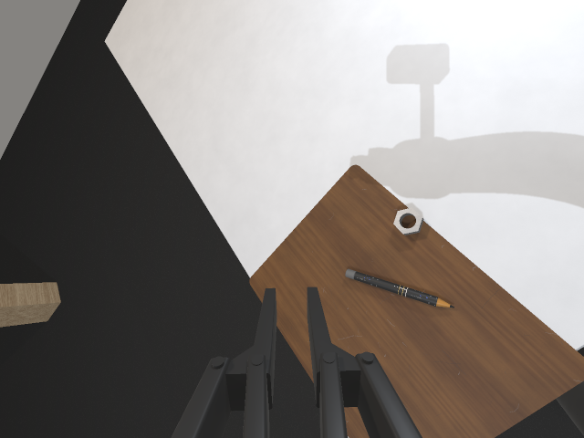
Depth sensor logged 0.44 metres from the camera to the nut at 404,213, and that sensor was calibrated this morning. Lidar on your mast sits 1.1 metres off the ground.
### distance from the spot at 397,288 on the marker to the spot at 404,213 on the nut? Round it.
Straight line: 0.12 metres.

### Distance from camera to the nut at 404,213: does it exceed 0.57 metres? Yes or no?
No.

